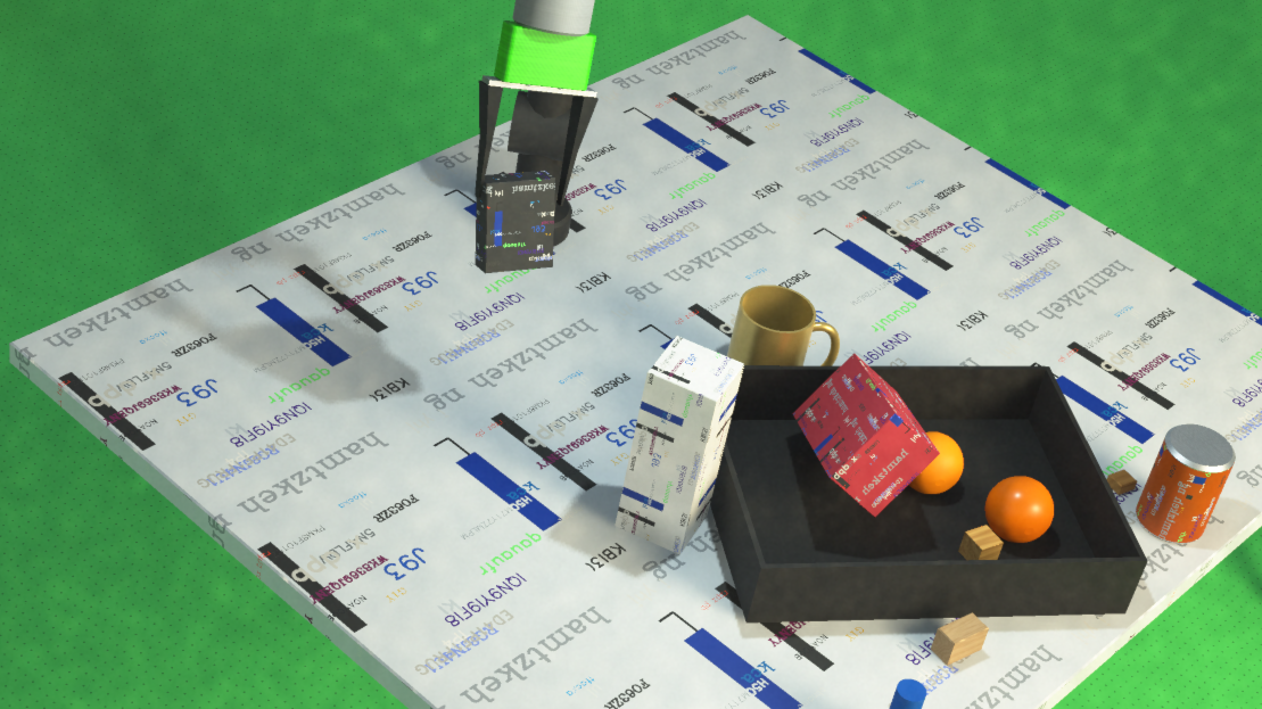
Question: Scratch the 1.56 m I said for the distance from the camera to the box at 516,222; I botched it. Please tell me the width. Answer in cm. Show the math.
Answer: Depth: about 217.1 cm
Endpoints: (476, 221), (553, 221)
Span in the image = 553 - 476 = 77 px
Focal length: about 2220 px
True span = depth * span in the image / focal length = 217.1 * 77 / 2220 = 7.5 cm
